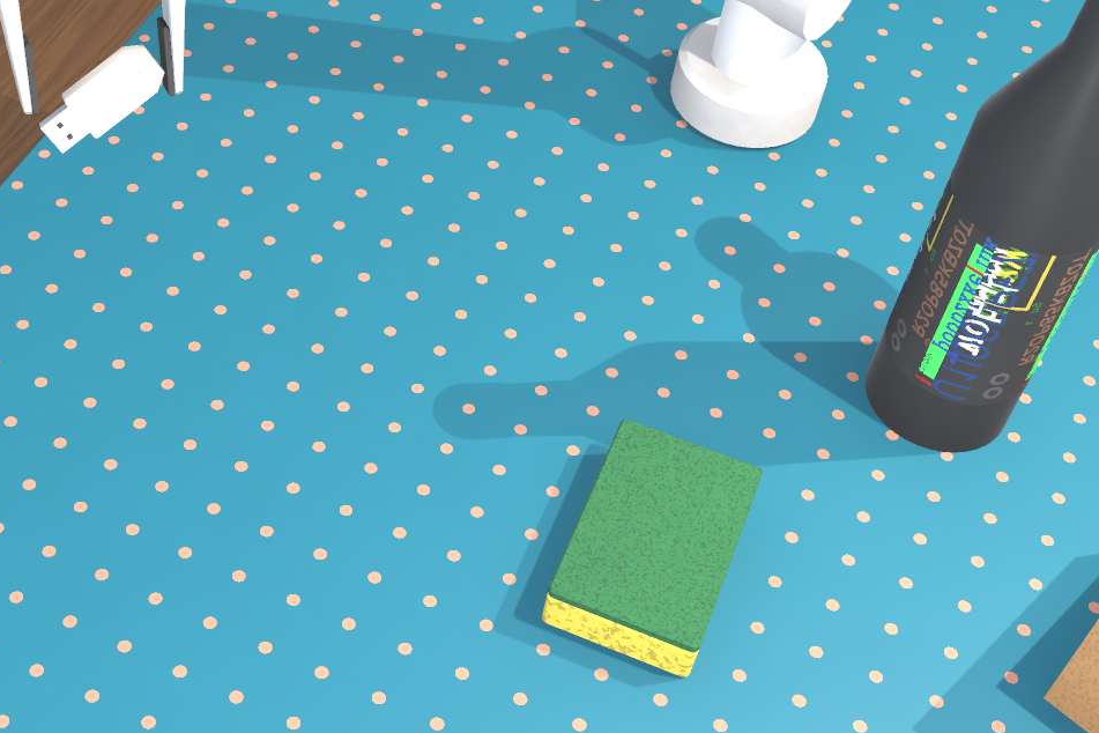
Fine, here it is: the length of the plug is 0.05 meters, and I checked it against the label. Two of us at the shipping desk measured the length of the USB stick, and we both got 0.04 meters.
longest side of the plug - 0.05 meters
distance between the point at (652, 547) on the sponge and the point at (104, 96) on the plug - 0.43 meters
